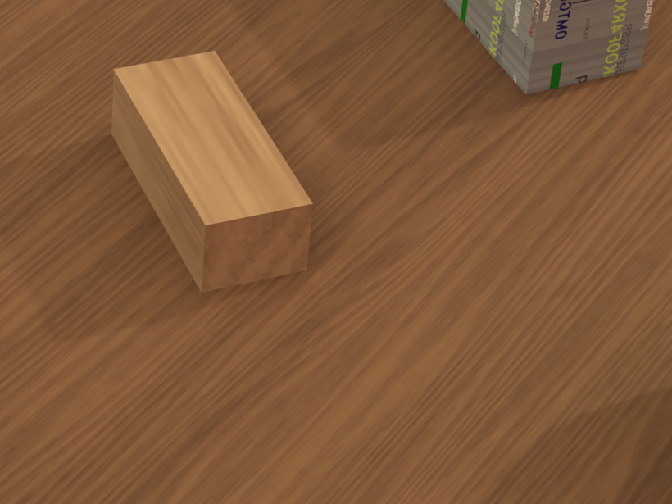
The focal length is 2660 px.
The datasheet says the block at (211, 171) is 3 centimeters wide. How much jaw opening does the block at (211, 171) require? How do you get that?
True span ≈ 3.0 cm (given)
No estimate is needed, so the answer is 3.0 cm.
